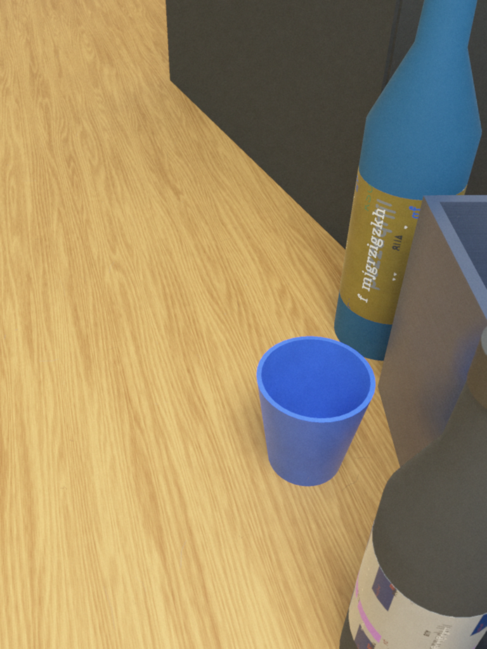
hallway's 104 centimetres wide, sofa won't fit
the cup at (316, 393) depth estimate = 44 centimetres
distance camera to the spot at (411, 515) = 23 centimetres
